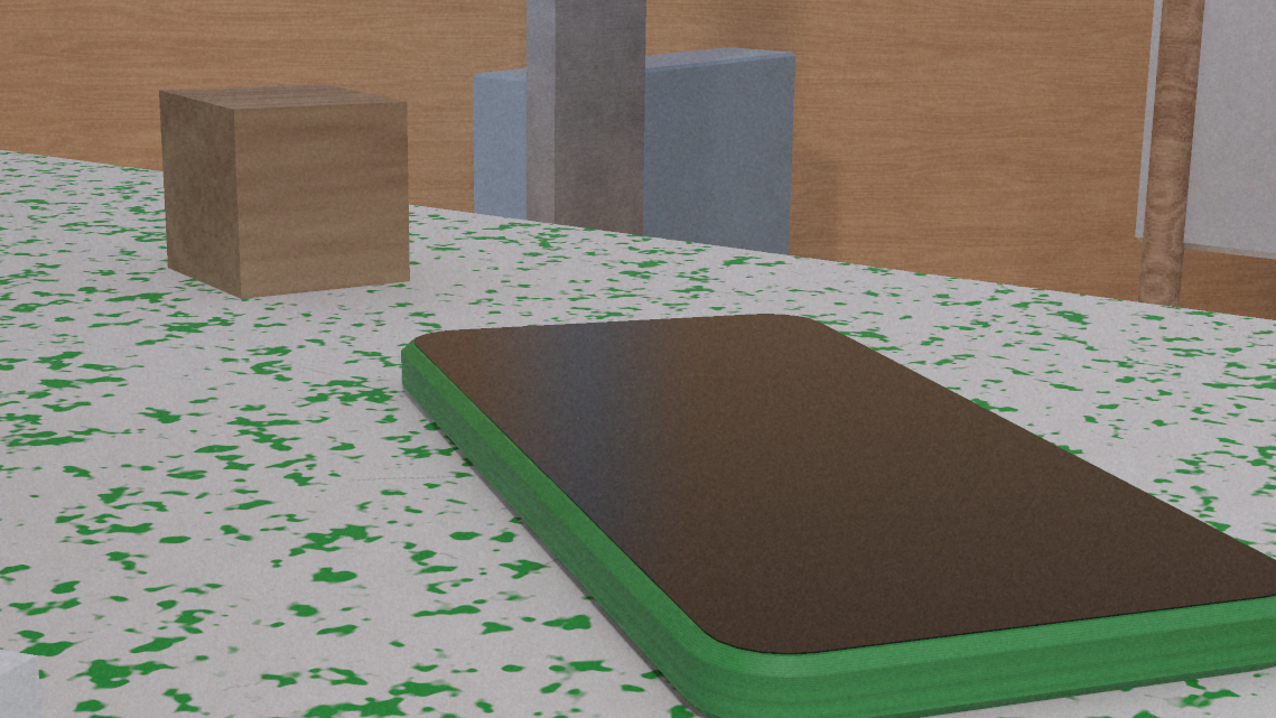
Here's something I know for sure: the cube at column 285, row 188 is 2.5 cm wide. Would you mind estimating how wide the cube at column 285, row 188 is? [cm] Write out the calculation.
Actual size = 2.5 cm, as given
There's nothing to calculate: the width is 2.5 cm.
